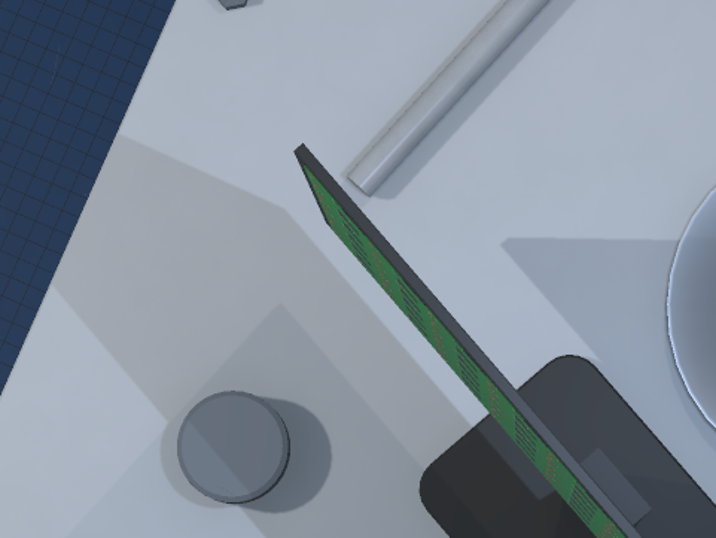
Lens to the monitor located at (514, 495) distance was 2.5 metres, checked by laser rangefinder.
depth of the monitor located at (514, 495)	2.5 metres
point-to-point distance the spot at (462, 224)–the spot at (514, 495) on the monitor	0.21 metres
